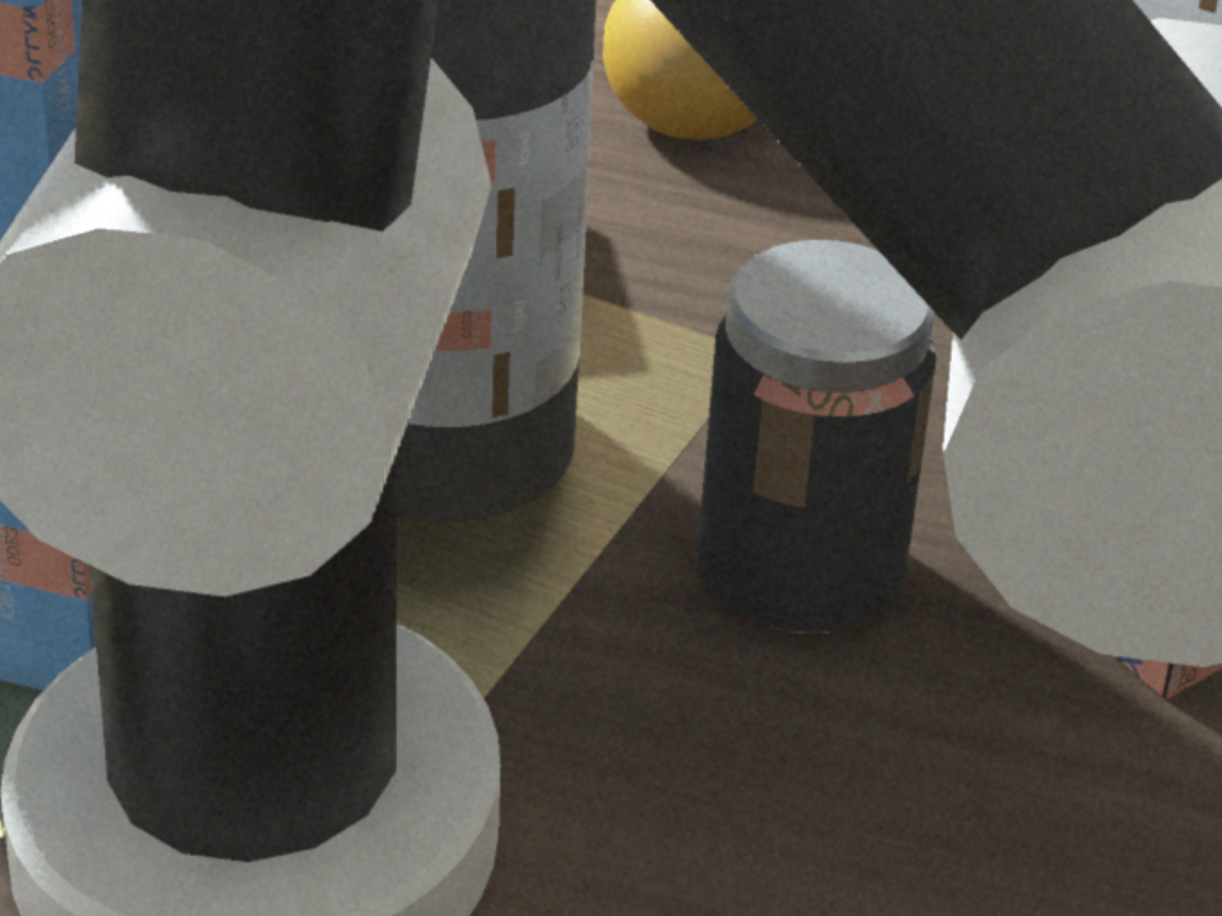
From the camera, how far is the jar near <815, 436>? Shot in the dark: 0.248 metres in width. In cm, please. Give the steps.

Actual size: about 6.6 cm
Endpoints: (709, 427), (923, 445)
Apparent size = sqrt((923 - 709)^2 + (445 - 427)^2) = 215 px
Focal length: about 2570 px
Depth = focal length * actual size / apparent size = 2570 * 6.6 / 215 = 78.9 cm
